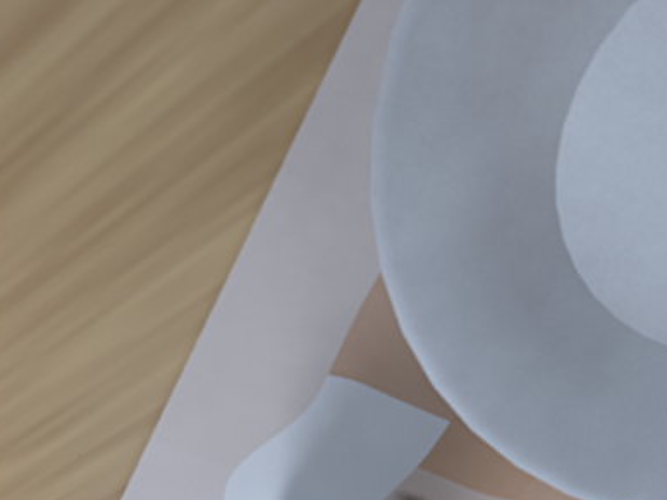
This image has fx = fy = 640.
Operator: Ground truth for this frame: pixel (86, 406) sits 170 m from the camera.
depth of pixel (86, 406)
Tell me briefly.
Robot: That 170 m doesn't fit this picture. I'd estimate 173 mm.
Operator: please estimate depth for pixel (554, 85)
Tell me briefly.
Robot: Estimated at 113 mm.
